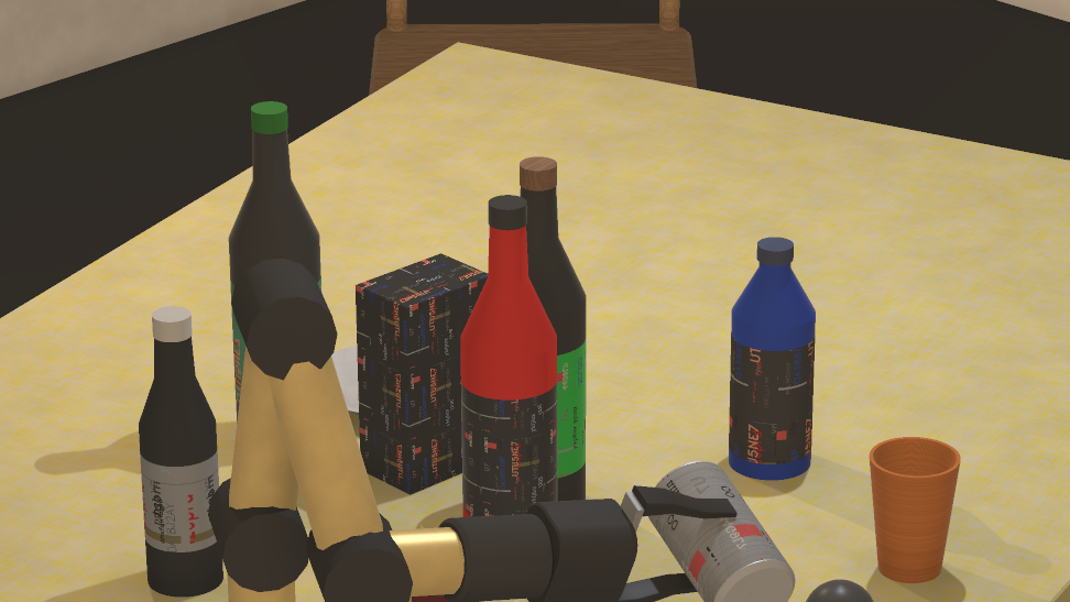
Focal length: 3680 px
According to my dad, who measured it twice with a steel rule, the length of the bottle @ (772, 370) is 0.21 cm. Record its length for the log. Roughly 0.21 m. The 0.21 cm figure must have the wrong number or unit.
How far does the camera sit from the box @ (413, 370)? 3.01 m.
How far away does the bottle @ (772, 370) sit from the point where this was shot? 3.04 m.
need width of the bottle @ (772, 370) 0.07 m.
